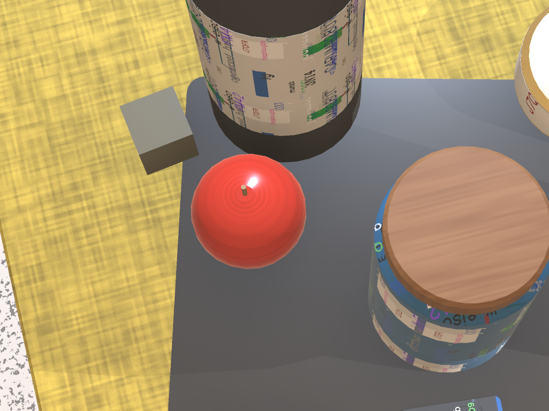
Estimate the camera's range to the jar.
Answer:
That's 52 cm.
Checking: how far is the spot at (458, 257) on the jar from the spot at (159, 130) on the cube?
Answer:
Looks like 20.9 cm.
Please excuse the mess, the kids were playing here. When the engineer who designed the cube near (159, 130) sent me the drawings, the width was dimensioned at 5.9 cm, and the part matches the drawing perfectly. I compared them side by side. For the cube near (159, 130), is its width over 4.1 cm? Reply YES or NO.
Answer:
YES.
